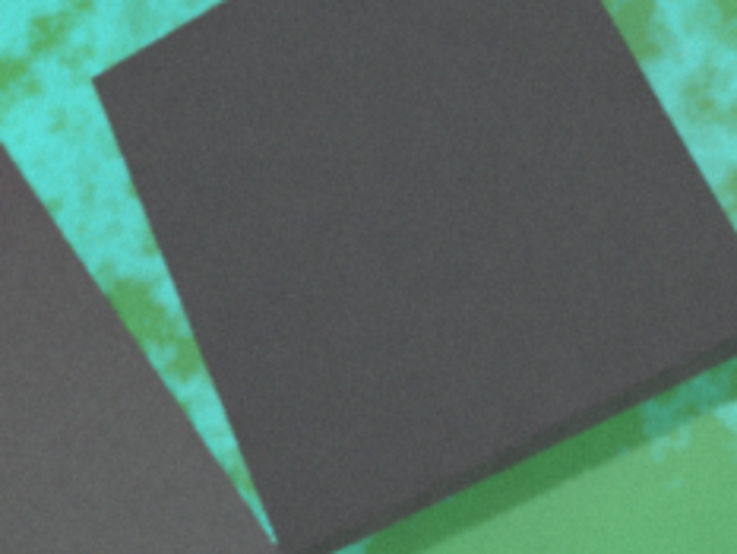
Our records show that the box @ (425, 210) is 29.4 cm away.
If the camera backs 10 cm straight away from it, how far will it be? 39.4 cm
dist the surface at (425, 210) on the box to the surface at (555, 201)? 3.3 cm
